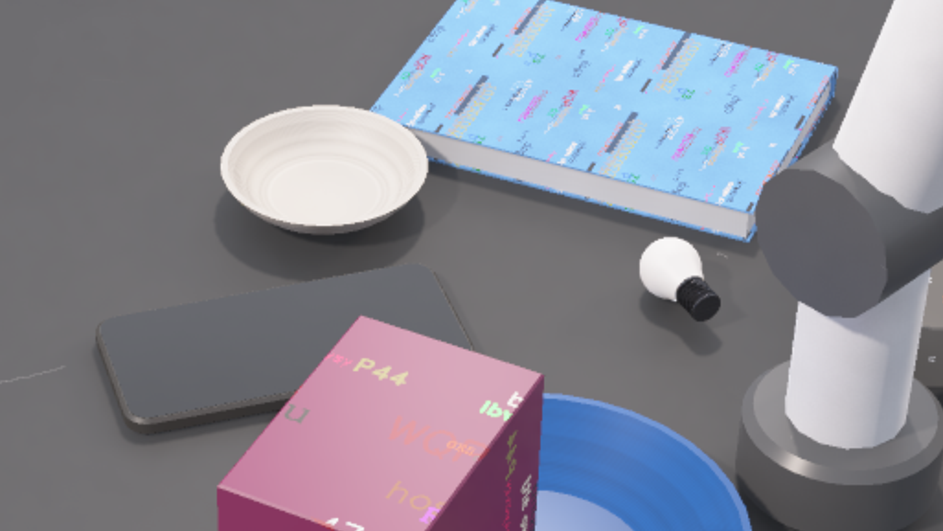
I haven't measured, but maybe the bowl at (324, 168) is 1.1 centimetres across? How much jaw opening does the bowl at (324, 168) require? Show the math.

Distance from the camera ~ 124.5 cm
Endpoints: (221, 163), (423, 176)
Size in the image = sqrt((423 - 221)**2 + (176 - 163)**2) = 202 px
Focal length ~ 2850 px
True size = distance from the camera * size in the image / focal length = 124.5 * 202 / 2850 = 8.8 cm
